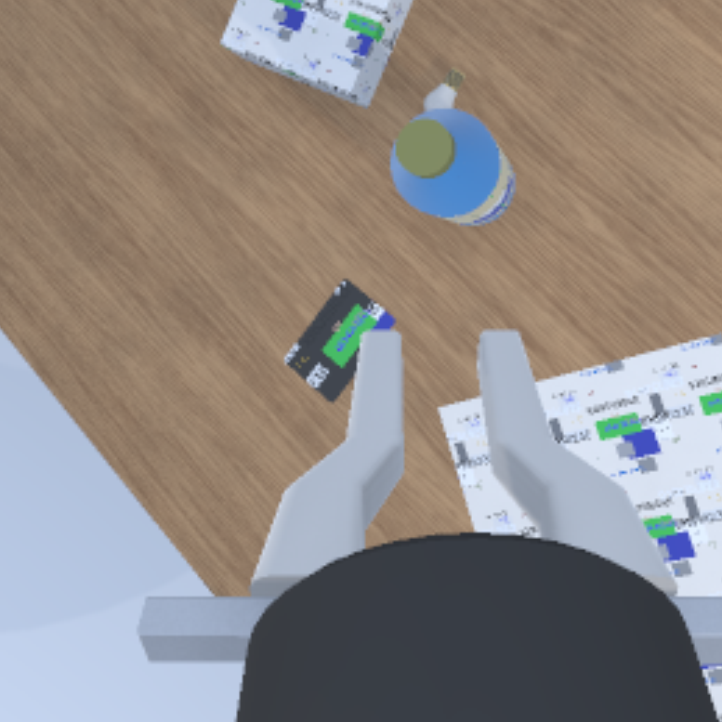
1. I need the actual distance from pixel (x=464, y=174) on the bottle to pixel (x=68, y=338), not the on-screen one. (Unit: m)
around 0.424 metres
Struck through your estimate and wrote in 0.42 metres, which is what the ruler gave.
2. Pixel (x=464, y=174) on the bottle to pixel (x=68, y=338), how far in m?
0.42 metres
